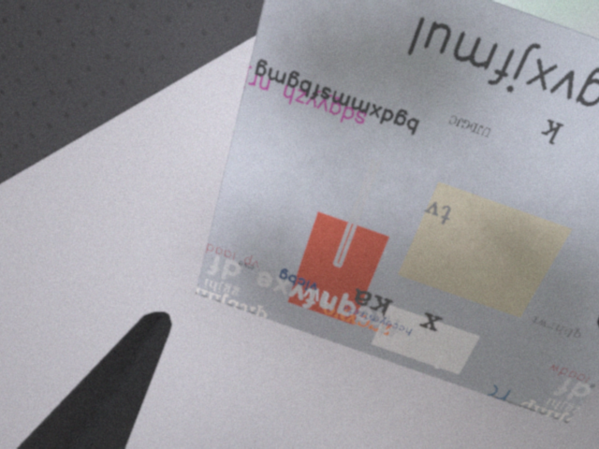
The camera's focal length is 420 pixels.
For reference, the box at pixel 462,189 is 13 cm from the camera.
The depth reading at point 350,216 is 14 cm.
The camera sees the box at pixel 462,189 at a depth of 13 cm.
